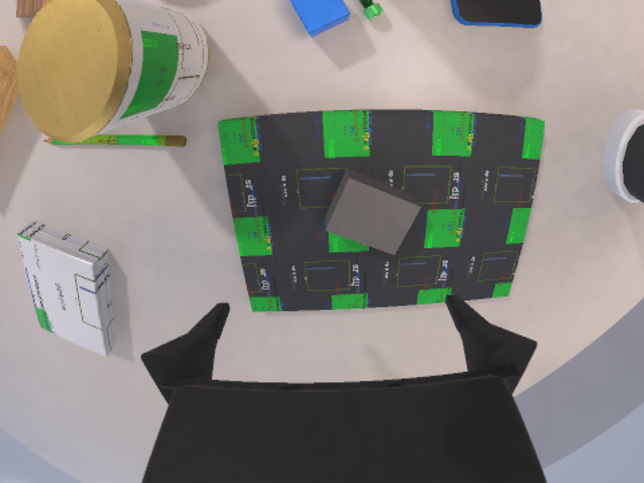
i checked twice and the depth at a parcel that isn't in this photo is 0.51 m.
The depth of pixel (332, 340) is 0.322 m.
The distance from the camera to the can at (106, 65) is 0.103 m.
